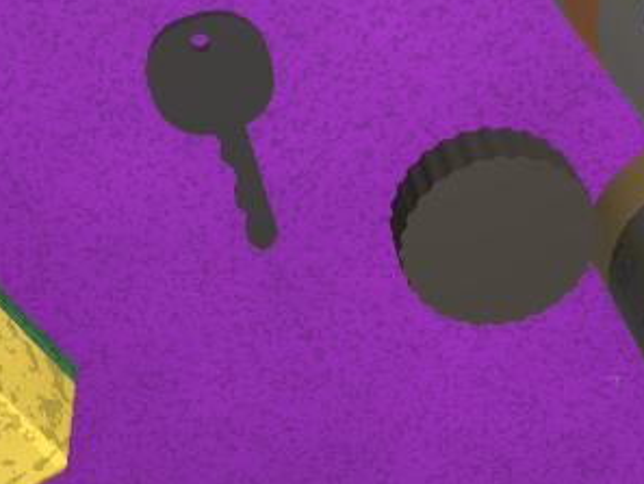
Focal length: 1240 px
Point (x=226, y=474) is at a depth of 30.6 cm.
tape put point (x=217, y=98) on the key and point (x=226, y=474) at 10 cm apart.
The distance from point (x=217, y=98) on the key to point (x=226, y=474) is 10 cm.
